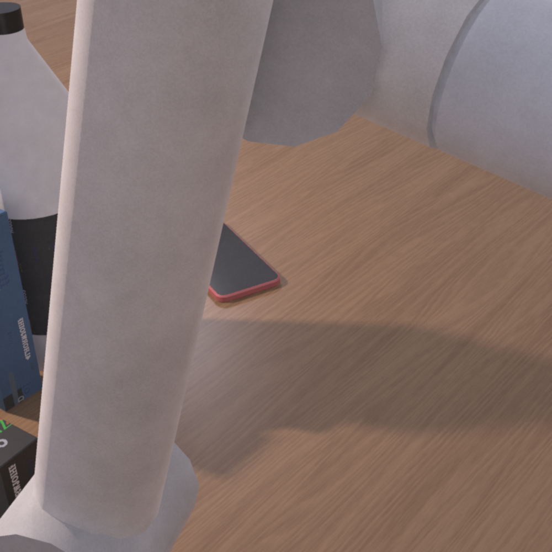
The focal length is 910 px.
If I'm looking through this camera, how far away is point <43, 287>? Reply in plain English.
It's 76 centimeters away.
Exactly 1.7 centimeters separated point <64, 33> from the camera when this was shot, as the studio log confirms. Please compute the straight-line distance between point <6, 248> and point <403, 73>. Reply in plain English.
roughly 47.9 centimeters
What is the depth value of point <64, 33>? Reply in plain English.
1.7 centimeters can't be right. It looks like about 161.7 centimeters.
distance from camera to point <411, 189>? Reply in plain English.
109 centimeters.
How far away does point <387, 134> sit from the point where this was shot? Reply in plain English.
122.5 centimeters.
